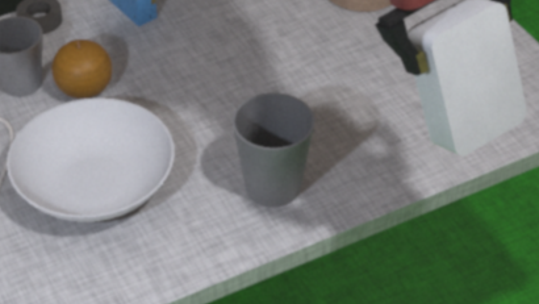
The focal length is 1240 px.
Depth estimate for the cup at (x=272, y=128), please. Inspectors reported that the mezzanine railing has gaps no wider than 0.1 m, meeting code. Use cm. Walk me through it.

Physical size: about 12.5 cm
Edge pixels: (273, 94), (273, 207)
Size in the image = 207 - 94 = 113 px
Depth = focal length * physical size / size in the image = 1240 * 12.5 / 113 = 137.2 cm
